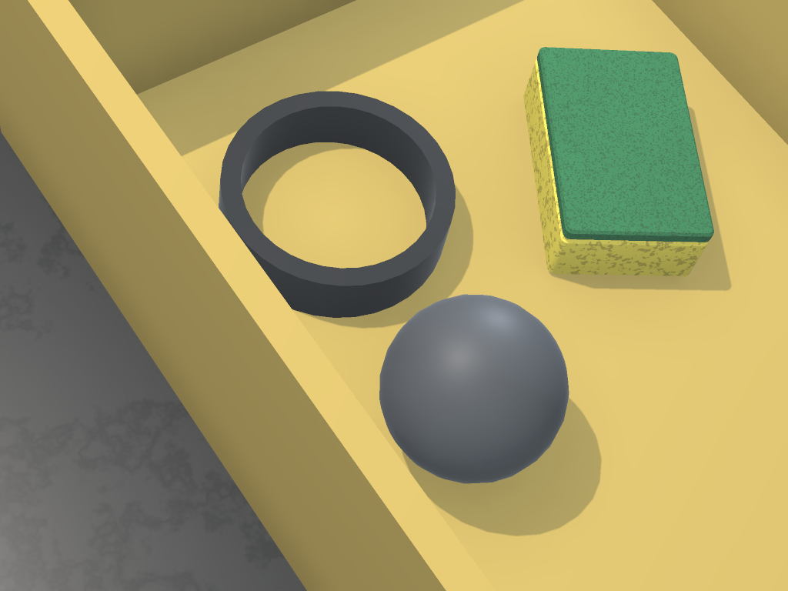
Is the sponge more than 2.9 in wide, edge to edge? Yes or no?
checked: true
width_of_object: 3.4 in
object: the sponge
yes
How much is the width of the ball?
approximately 3.3 in
